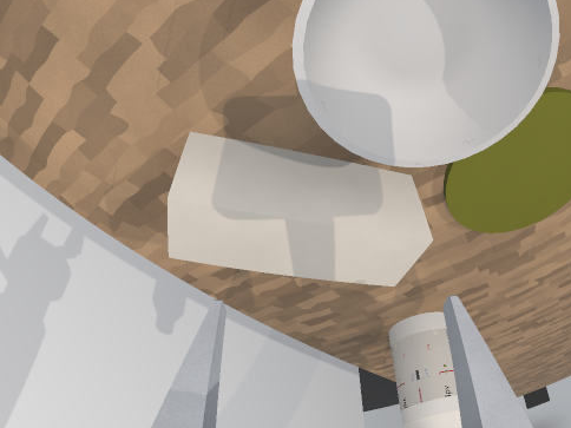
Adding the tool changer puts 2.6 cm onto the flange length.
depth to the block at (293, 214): 12.6 cm.
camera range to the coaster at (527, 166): 14.8 cm.
